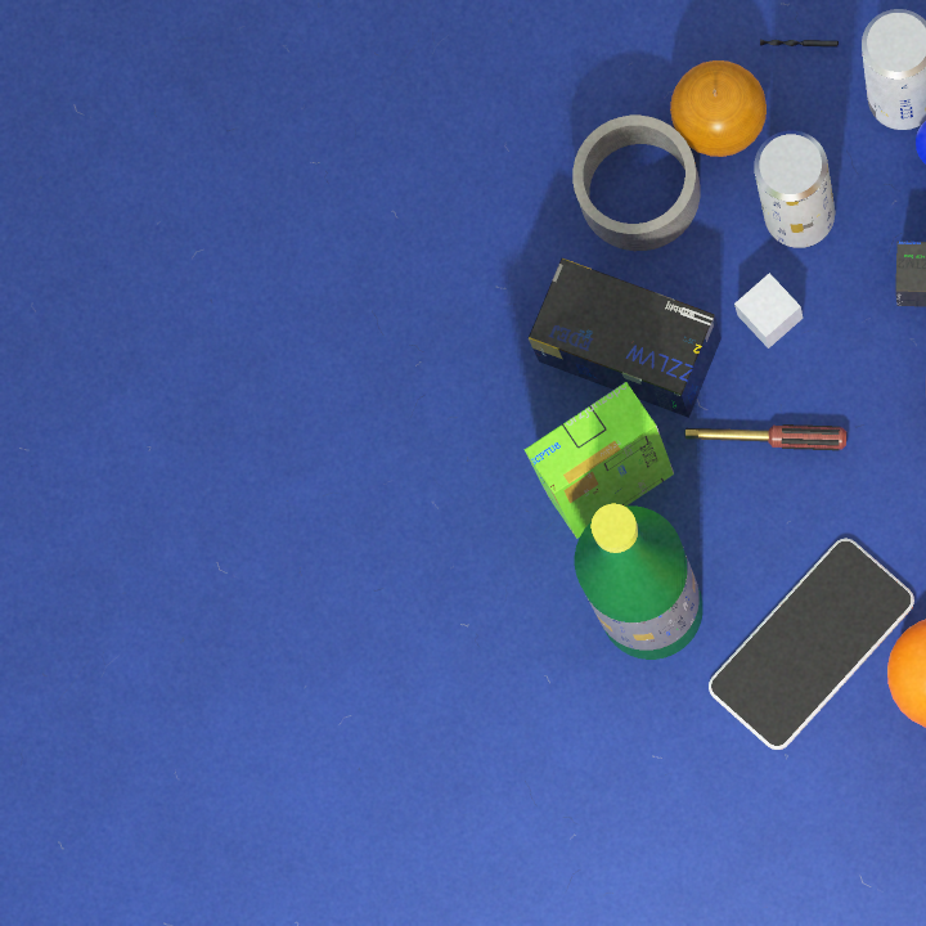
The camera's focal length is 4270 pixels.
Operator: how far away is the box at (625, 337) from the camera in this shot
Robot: The box at (625, 337) is at a depth of 3.11m.
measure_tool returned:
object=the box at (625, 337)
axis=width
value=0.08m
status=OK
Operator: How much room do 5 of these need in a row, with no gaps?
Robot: That would be 0.4m.
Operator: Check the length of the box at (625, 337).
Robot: The overall length of the box at (625, 337) works out to 0.13m.
